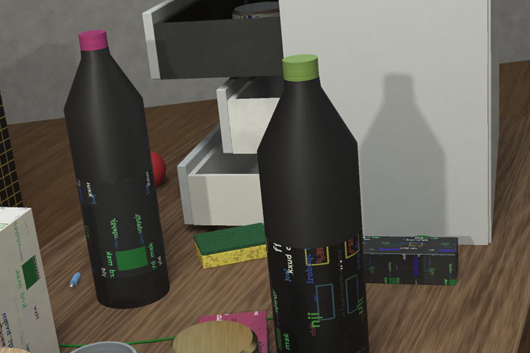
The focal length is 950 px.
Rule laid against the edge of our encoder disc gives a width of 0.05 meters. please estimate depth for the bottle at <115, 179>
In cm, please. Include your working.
Physical span ≈ 8.6 cm
Endpoints: (75, 174), (152, 163)
Span in pixels = √((152 − 75)² + (174 − 163)²) = 78 px
Distance from the camera = focal length × physical span ÷ span in pixels = 950 × 8.6 ÷ 78 = 104.7 cm
